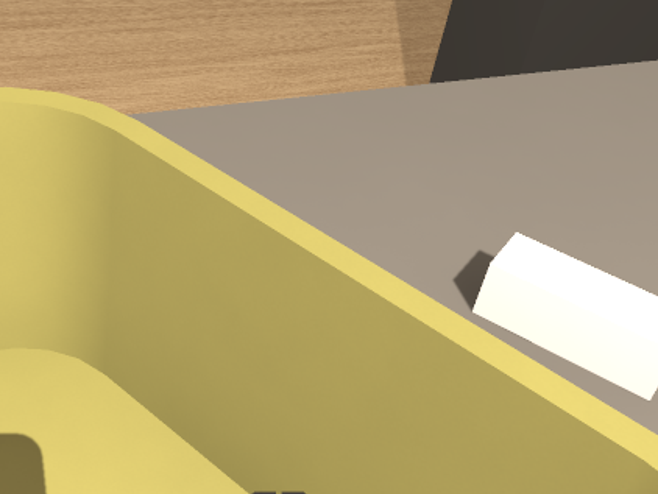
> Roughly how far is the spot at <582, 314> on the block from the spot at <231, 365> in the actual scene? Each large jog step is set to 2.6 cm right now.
13.6 cm
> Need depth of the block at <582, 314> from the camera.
29.3 cm
